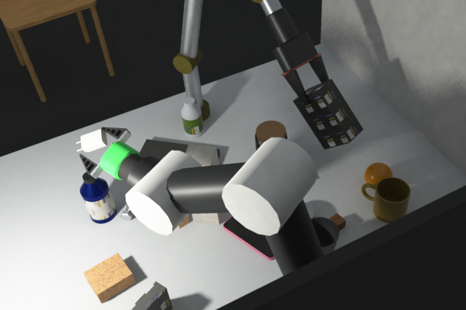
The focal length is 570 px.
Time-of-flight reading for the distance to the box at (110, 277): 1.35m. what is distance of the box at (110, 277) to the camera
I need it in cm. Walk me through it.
Distance from the camera = 135.0 cm, as given
Answer: 135.0 cm
